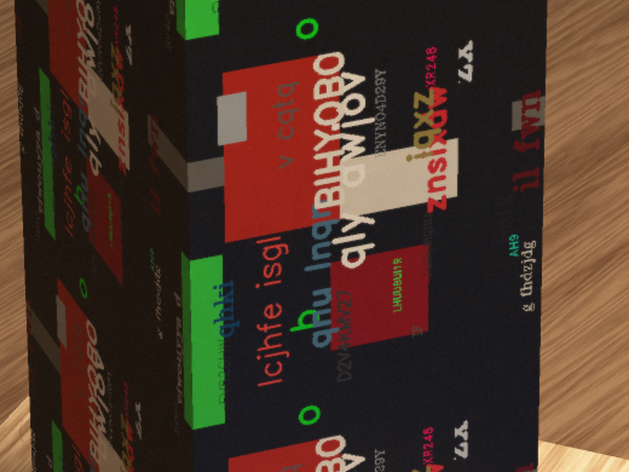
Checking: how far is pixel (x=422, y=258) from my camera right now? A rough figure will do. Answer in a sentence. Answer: Measured from the camera, pixel (x=422, y=258) is 33 inches away.
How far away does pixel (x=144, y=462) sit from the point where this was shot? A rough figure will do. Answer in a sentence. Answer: Measured from the camera, pixel (x=144, y=462) is 34 inches away.
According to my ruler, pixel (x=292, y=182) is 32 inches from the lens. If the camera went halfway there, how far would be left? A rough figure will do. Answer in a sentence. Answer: It works out to 16 inches.
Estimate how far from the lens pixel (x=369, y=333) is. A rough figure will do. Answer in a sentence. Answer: Pixel (x=369, y=333) sits 33 inches from the camera.
